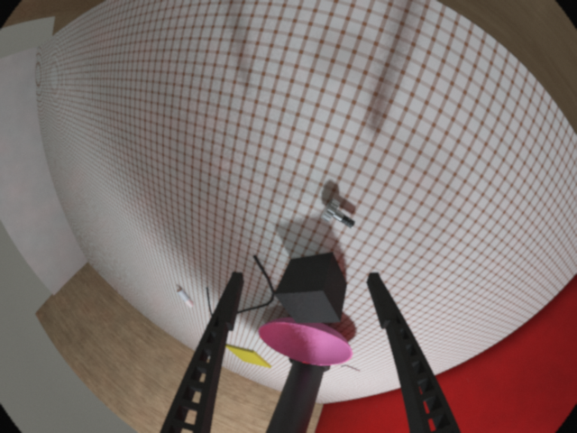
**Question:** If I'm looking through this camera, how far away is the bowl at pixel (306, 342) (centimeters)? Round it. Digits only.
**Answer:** 33

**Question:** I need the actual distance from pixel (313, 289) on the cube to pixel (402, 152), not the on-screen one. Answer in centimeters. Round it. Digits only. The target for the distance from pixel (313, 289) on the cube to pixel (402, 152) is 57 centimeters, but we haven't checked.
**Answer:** 13

